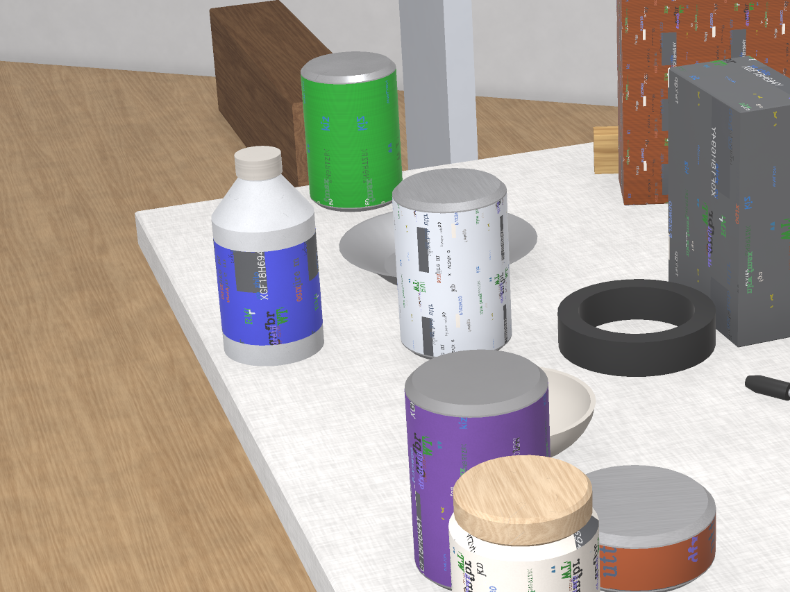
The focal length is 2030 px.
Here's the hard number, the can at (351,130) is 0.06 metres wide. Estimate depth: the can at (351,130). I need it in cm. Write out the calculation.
Real size = 6.0 cm (from the question)
Opposite edges: (305, 134), (399, 128)
Size in the image = √((399 - 305)² + (134 - 128)²) = 94 px
Distance from the camera = focal length × real size / size in the image = 2030 × 6.0 / 94 = 129.6 cm
